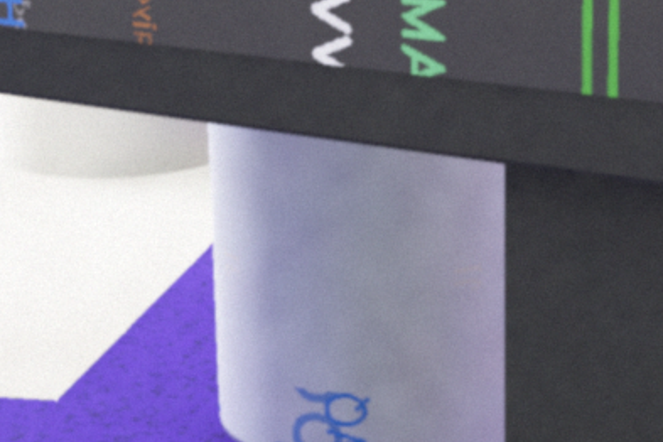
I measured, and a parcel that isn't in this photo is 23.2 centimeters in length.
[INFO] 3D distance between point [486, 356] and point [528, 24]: 16.8 centimeters
